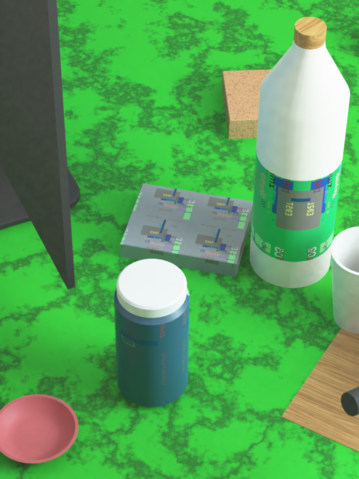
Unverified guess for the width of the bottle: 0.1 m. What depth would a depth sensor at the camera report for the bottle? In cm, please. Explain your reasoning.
Actual size ≈ 8.6 cm
Endpoints: (256, 147), (342, 157)
Size in the image = √((342 - 256)² + (157 - 147)²) = 87 px
Focal length ≈ 1410 px
Distance from the camera = focal length · actual size / size in the image = 1410 · 8.6 / 87 = 139.4 cm
